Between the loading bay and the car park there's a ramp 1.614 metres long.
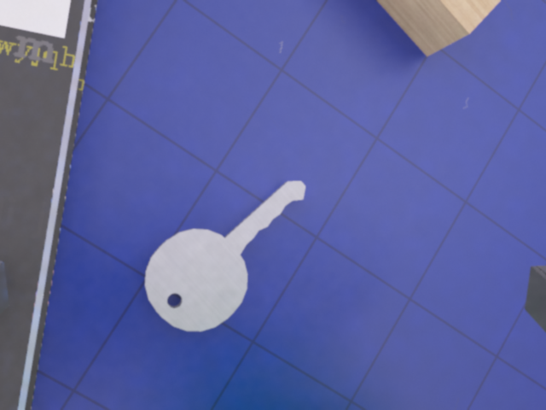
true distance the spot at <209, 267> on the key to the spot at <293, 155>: 0.04 metres
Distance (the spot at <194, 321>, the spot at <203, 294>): 0.008 metres
